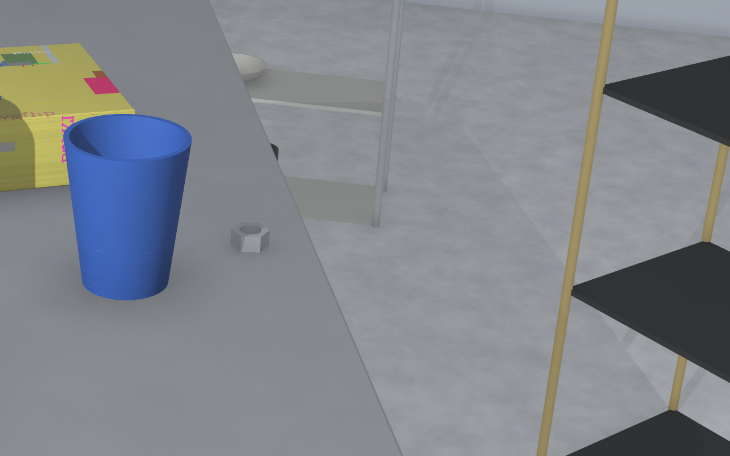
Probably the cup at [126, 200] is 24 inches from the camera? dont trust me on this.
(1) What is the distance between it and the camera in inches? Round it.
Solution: approximately 30 inches
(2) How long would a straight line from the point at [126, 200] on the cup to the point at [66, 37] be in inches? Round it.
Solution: approximately 18 inches
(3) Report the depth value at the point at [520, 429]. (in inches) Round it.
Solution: approximately 85 inches
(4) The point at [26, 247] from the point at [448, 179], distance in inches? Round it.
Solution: approximately 84 inches
